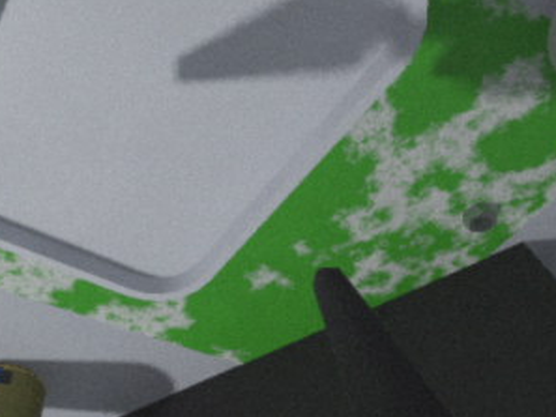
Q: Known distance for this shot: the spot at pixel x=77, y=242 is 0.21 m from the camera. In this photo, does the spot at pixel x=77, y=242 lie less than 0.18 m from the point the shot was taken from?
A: No.
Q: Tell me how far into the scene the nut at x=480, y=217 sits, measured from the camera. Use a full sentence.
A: The depth of the nut at x=480, y=217 is 0.24 m.
